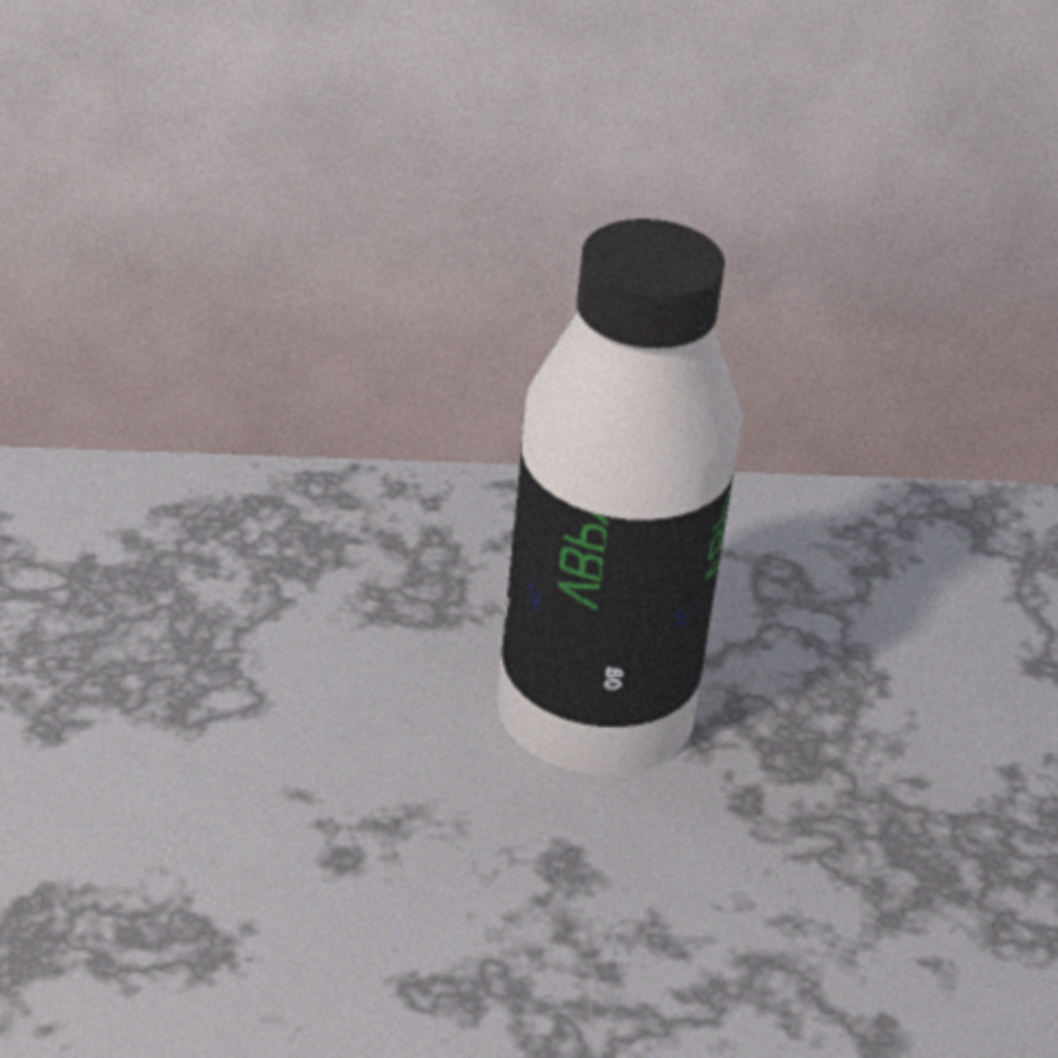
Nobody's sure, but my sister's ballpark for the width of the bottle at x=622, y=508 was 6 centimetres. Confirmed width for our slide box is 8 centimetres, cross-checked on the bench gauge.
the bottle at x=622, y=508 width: 5 centimetres
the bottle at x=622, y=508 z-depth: 57 centimetres
